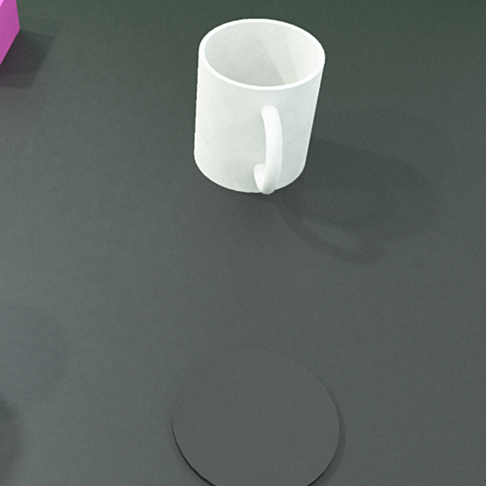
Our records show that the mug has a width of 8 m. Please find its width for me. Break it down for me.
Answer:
8 m can't be right, so I'll go by the picture.
Depth ≈ 51.6 cm
Edge pixels: (197, 95), (313, 115)
Size in the image = √((313 - 197)² + (115 - 95)²) = 118 px
Focal length ≈ 760 px
Actual size = depth × size in the image / focal length = 51.6 × 118 / 760 = 8.0 cm
